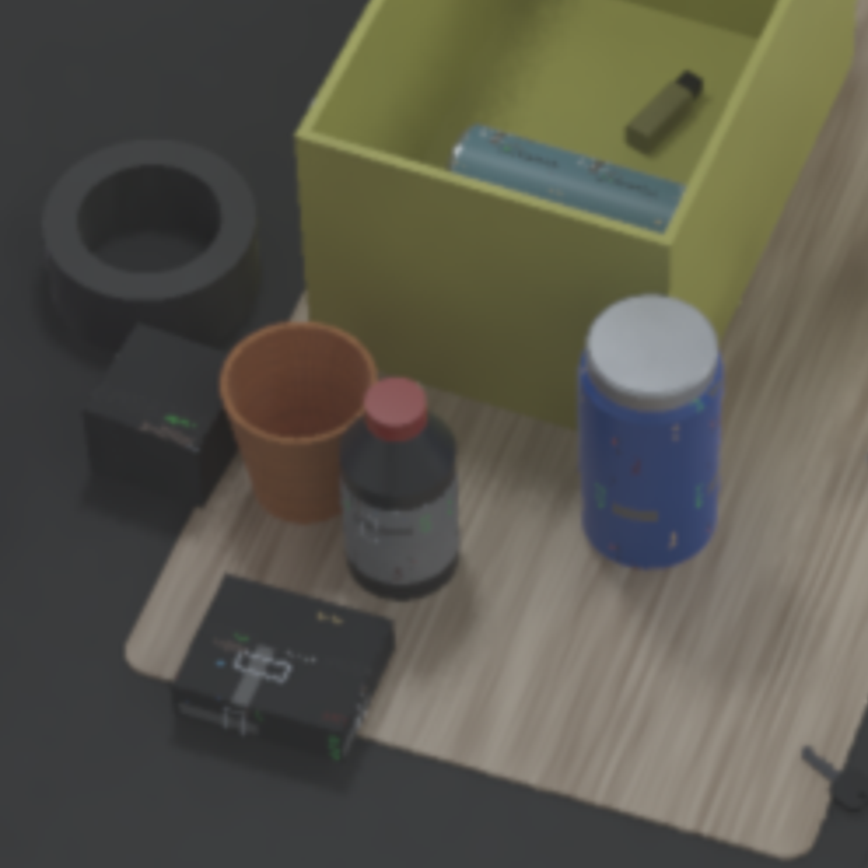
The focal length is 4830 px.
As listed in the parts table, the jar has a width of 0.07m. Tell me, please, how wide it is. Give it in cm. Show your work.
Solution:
True size ≈ 7.0 cm (given)
So the width is 7.0 cm.
